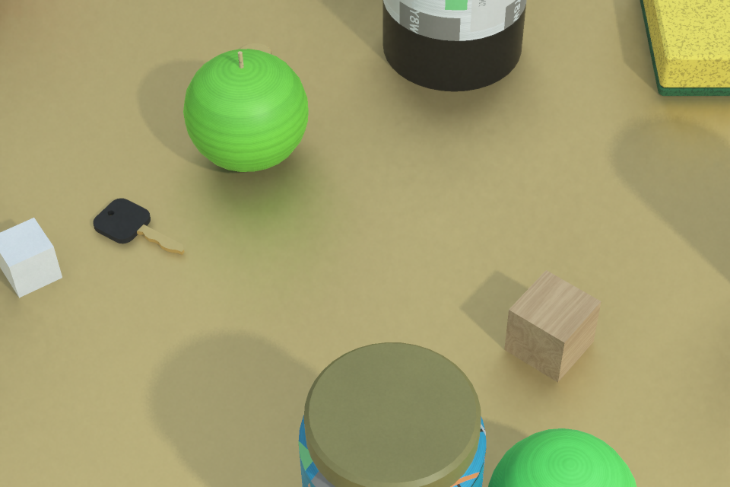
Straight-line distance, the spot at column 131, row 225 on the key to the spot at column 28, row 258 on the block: 2.6 in.
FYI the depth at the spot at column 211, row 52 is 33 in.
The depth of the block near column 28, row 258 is 27.2 in.
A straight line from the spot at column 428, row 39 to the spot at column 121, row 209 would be 8.1 in long.
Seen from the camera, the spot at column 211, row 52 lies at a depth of 33 in.
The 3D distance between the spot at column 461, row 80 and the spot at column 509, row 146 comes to 2.2 in.
